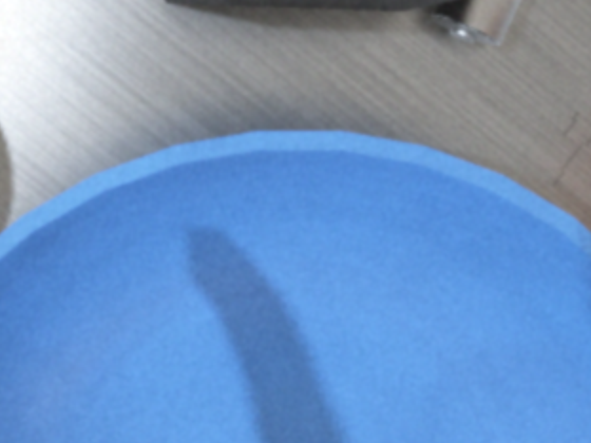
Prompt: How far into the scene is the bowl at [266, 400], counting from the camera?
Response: Maybe 195 millimetres.

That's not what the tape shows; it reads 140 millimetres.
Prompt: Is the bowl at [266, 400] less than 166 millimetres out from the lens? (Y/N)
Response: Y.

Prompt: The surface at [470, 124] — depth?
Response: It's 139 millimetres away.

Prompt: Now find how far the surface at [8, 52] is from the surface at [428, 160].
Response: 60 millimetres

